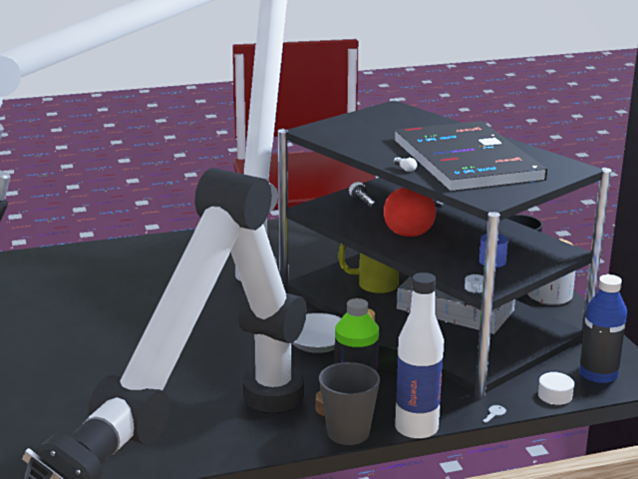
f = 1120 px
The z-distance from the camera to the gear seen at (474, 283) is 1.6 metres.
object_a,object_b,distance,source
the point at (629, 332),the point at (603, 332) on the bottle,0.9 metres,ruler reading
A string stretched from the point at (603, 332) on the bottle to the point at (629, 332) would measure 0.9 metres.
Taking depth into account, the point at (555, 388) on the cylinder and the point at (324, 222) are 0.5 metres apart.
